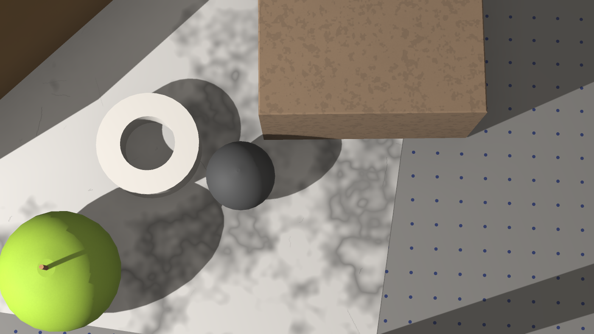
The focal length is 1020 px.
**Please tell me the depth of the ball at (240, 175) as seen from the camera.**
Roughly 56.6 cm

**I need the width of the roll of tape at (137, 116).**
Roughly 5.9 cm

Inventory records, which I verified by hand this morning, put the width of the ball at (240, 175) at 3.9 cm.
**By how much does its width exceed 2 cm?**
1.9 cm

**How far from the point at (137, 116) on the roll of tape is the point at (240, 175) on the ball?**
Roughly 7.5 cm

